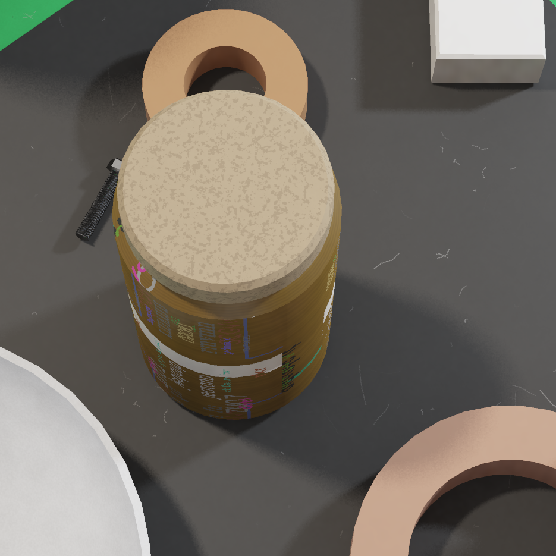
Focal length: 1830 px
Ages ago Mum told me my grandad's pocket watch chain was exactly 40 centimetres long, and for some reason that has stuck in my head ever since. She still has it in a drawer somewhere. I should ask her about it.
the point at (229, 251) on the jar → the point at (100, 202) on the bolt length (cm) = 16.6
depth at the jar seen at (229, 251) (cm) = 54.6
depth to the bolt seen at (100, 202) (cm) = 70.1
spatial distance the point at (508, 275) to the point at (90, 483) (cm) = 17.9
